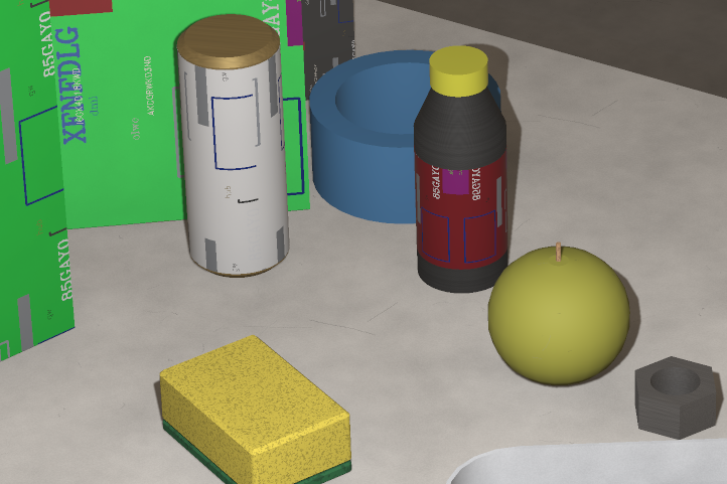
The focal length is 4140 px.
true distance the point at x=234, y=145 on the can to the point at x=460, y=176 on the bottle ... 0.12 meters
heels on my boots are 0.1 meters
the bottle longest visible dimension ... 0.13 meters
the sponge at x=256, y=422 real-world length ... 0.09 meters
